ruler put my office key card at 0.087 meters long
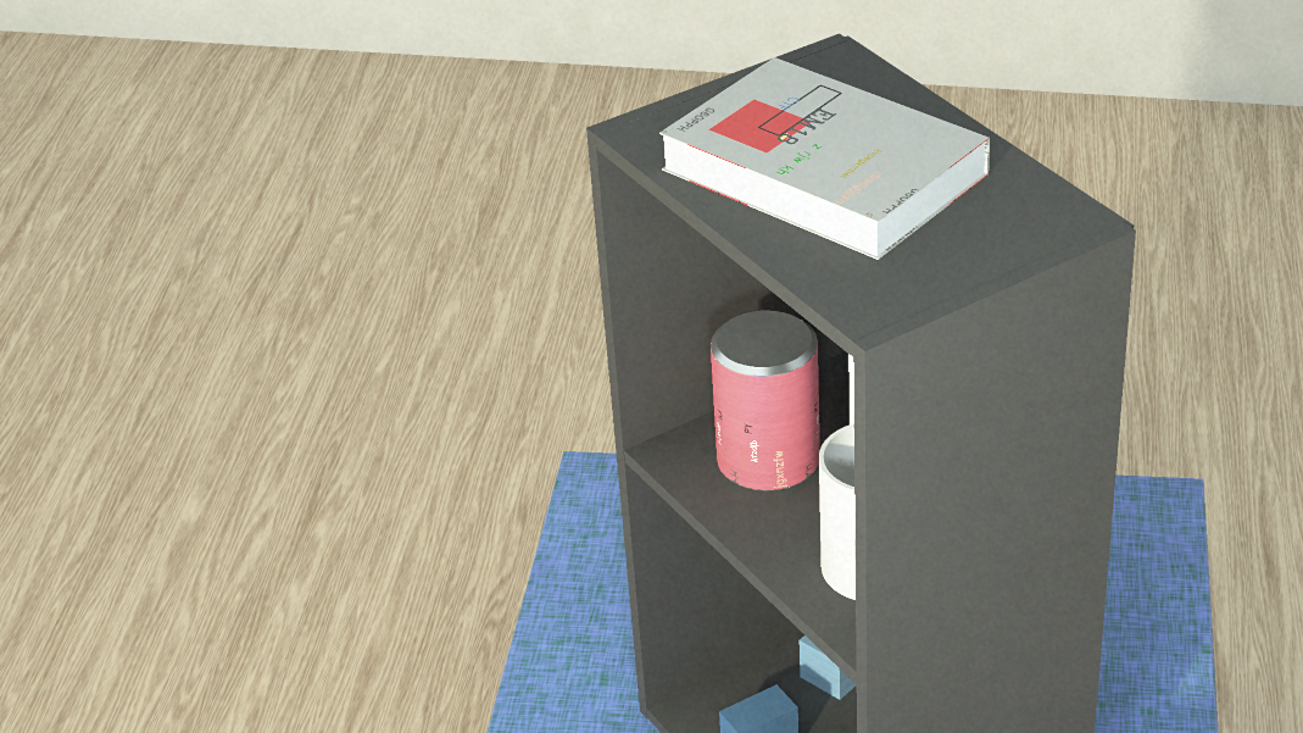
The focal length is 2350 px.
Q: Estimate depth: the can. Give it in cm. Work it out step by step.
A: Physical size ≈ 12.6 cm
Edges: (763, 311), (768, 490)
Apparent size = √((768 - 763)² + (490 - 311)²) = 179 px
Distance from the camera = focal length × physical size / apparent size = 2350 × 12.6 / 179 = 165.4 cm
